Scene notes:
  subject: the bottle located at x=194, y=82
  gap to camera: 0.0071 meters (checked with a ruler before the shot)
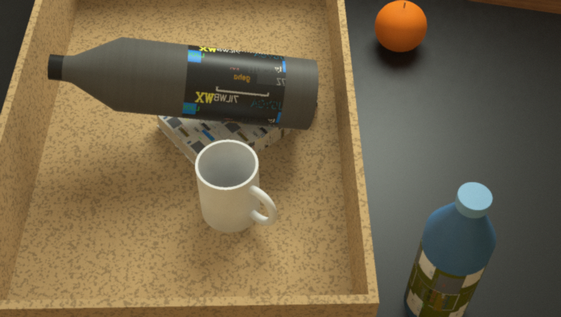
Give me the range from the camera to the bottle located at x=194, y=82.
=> 0.0071 meters can't be right. It looks like about 0.804 meters.
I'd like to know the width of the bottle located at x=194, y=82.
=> About 0.085 meters
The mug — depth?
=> About 0.781 meters
